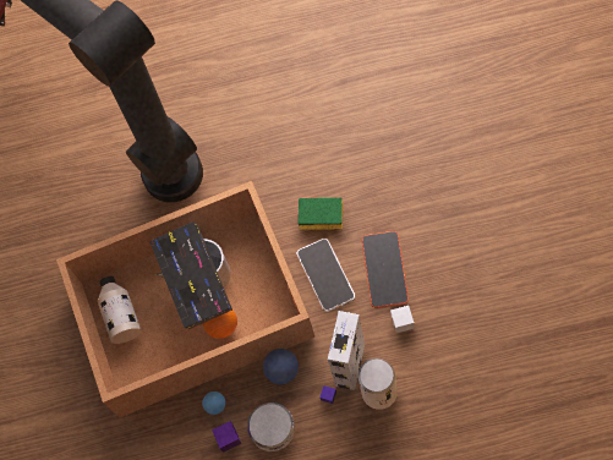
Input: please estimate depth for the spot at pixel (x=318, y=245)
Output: Approximately 223 cm.
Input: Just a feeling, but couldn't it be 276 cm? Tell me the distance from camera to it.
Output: Approximately 223 cm.
